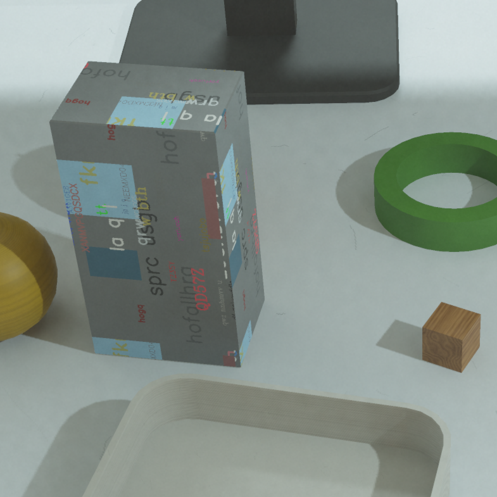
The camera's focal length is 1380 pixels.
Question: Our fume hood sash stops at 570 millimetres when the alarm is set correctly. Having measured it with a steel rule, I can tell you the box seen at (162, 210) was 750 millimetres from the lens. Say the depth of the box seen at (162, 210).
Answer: It's 750 millimetres, as stated.

